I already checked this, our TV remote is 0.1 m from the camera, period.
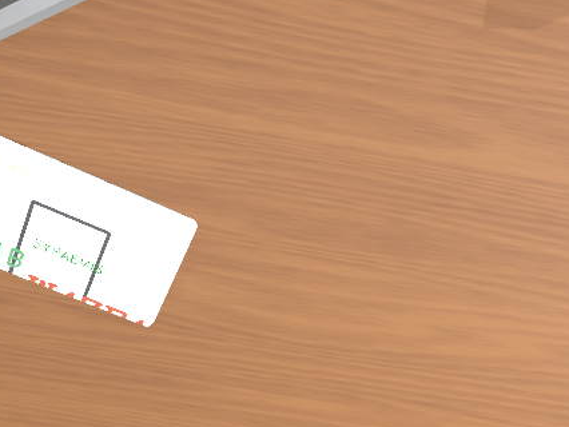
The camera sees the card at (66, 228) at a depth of 0.261 m.
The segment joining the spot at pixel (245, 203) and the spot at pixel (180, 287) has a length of 0.046 m.
